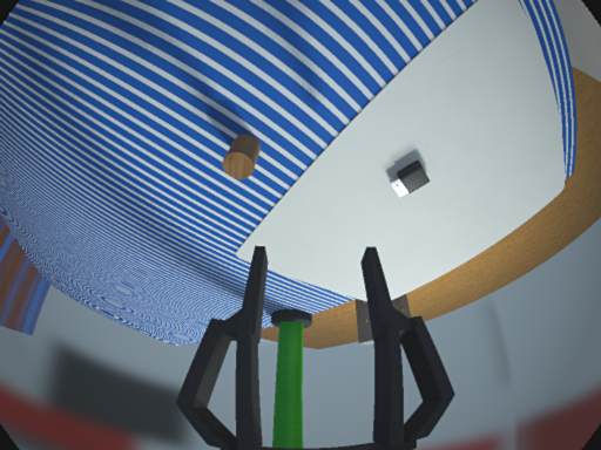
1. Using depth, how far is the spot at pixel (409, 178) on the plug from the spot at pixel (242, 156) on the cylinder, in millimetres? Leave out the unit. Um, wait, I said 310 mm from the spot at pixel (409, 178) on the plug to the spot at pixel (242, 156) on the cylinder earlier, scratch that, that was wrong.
134
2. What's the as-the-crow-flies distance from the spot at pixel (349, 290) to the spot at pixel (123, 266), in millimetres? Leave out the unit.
435
